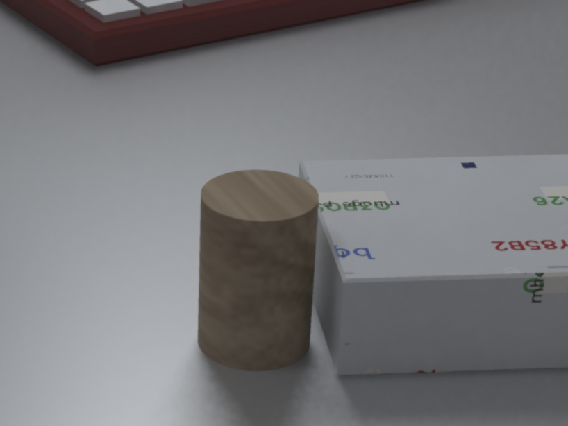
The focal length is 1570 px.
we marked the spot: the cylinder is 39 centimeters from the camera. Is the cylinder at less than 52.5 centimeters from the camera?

Yes.

